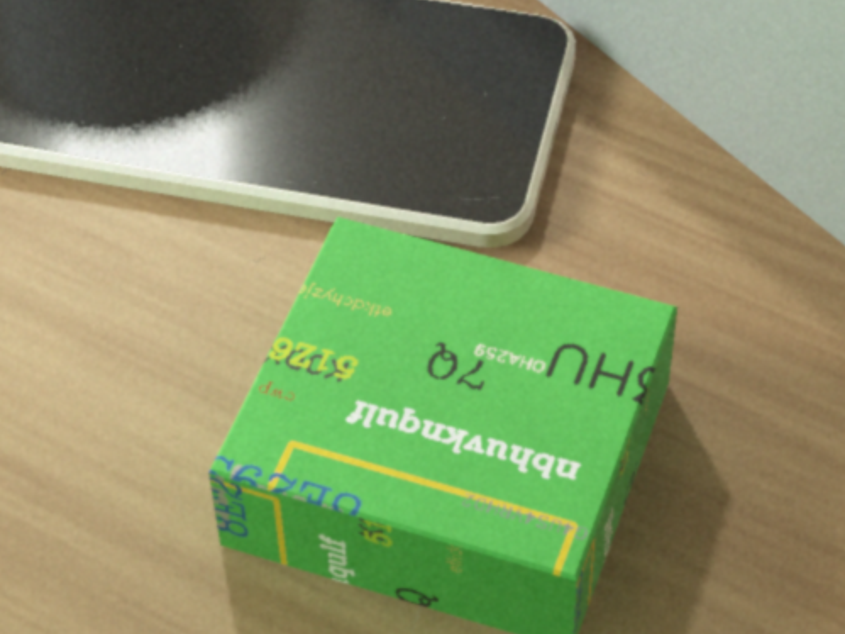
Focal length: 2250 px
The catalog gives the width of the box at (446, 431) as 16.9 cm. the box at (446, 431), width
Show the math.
Actual size ≈ 16.9 cm (as stated)
Answer: 16.9 cm
